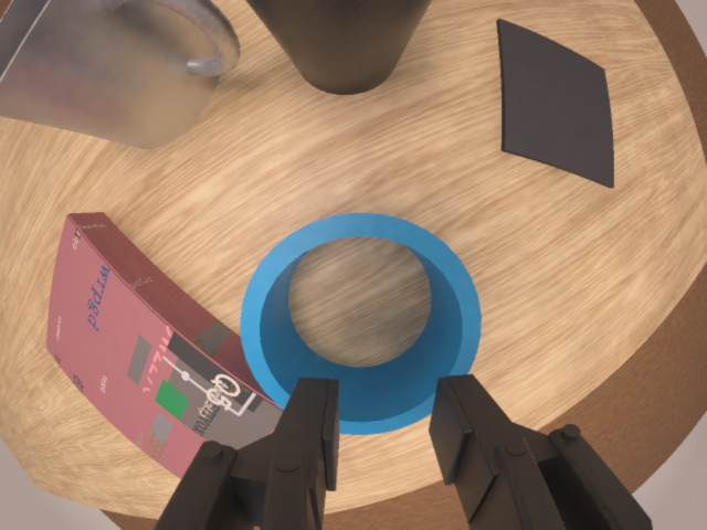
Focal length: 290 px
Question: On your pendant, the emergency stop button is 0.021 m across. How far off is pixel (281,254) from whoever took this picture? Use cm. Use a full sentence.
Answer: The range from the camera to pixel (281,254) is 9.5 cm.

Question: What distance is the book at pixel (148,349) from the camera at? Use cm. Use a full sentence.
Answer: Seen from the camera, the book at pixel (148,349) lies at a depth of 11.9 cm.

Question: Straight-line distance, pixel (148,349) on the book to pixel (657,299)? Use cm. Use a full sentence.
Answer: The Euclidean distance from pixel (148,349) on the book to pixel (657,299) measures 37.8 cm.

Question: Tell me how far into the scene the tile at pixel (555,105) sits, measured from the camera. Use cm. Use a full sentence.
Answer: In camera coordinates, the tile at pixel (555,105) has a depth of 12.2 cm.

